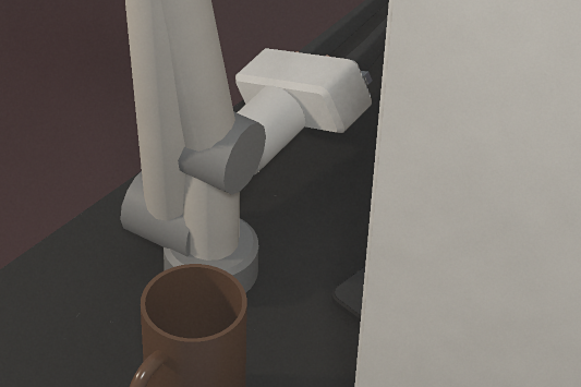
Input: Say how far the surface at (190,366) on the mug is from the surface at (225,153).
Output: 14.9 cm.
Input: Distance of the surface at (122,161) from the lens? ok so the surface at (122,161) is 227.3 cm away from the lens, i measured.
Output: 227.3 cm.
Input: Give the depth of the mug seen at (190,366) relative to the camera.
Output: 96.9 cm.
